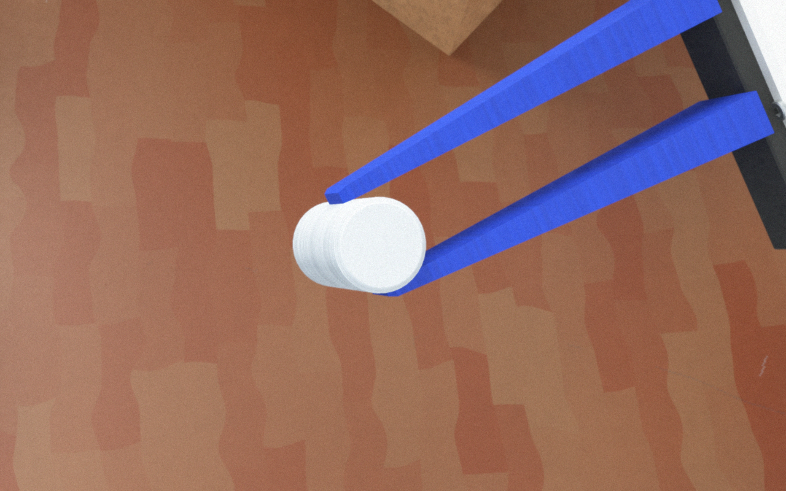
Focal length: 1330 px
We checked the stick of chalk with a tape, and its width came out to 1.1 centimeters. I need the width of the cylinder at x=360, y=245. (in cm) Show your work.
Distance ≈ 27.0 cm
Endpoints: (359, 199), (359, 290)
Apparent span = 290 − 199 = 91 px
Actual span = distance × apparent span / focal length = 27.0 × 91 / 1330 = 1.8 cm
